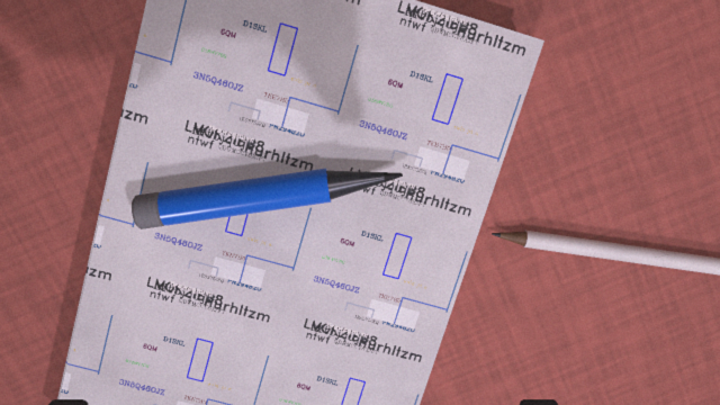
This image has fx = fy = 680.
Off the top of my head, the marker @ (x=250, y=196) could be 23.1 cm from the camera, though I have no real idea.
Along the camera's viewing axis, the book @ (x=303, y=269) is 28.9 cm out.
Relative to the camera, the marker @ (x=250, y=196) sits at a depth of 26.7 cm.
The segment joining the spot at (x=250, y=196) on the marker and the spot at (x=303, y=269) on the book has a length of 4.2 cm.
